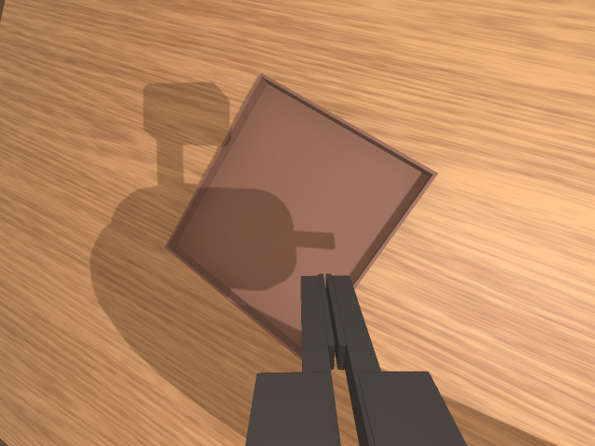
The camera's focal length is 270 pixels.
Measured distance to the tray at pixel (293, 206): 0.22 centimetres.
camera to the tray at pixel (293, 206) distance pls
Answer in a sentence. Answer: I think there's been a mix-up: it looks like 21.6 centimetres, not 0.22 centimetres.
